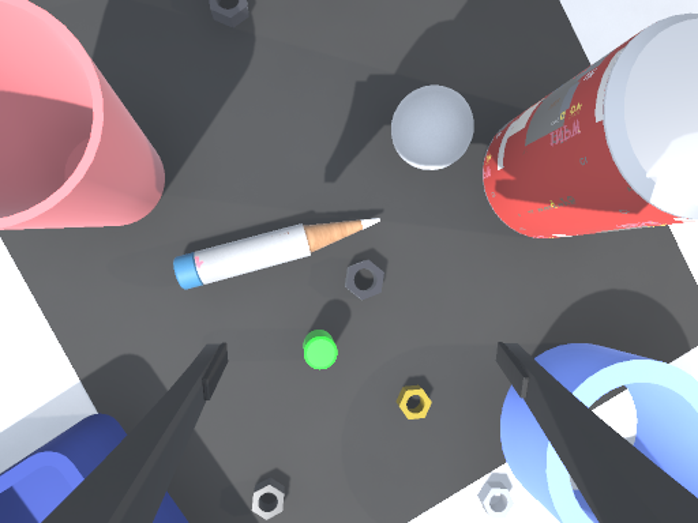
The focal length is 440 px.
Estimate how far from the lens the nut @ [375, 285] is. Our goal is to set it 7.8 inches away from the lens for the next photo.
Around 9.5 inches
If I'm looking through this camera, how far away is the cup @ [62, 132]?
Around 8.4 inches
